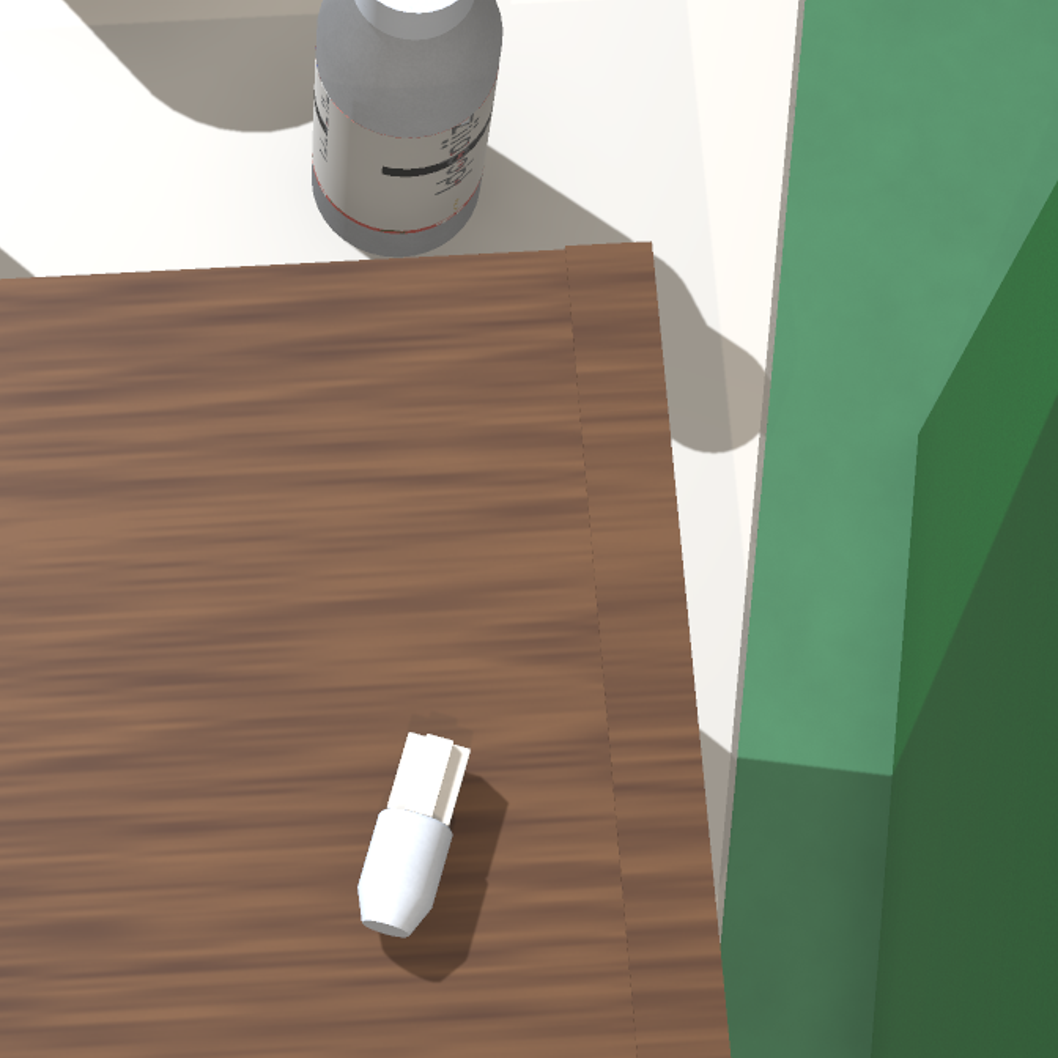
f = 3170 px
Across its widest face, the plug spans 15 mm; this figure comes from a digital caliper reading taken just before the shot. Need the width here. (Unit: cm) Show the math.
True size = 1.5 cm (your figure)
There's nothing to calculate: the width is 1.5 cm.
